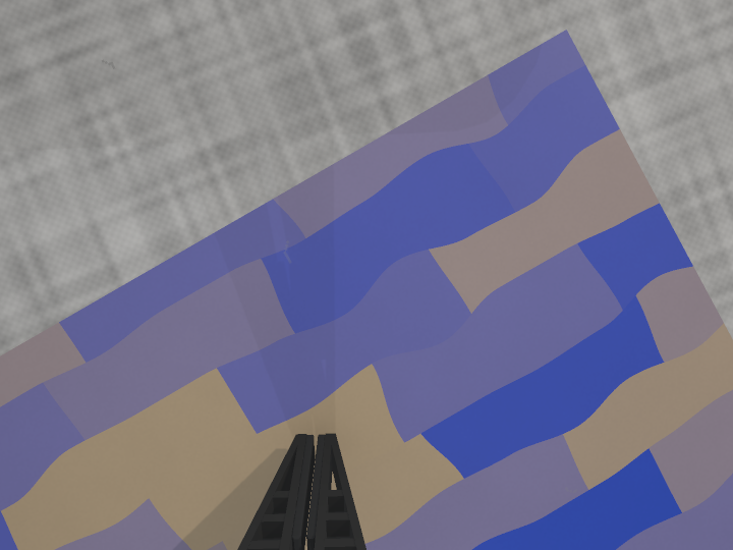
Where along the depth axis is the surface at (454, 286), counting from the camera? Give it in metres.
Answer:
Roughly 0.111 metres from the viewpoint.
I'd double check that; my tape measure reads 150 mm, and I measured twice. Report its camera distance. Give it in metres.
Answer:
0.15 metres, as you mentioned.
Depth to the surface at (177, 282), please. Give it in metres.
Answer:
0.145 metres.
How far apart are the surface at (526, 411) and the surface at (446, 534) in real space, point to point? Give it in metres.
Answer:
It comes to 0.048 metres.
